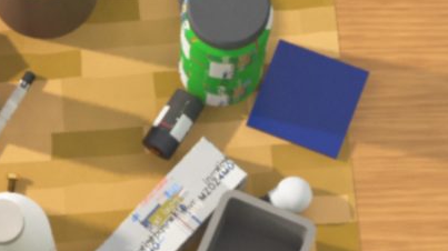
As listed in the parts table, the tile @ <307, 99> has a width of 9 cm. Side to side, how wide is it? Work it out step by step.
True span = 9.0 cm (as stated)
So the width is 9.0 cm.
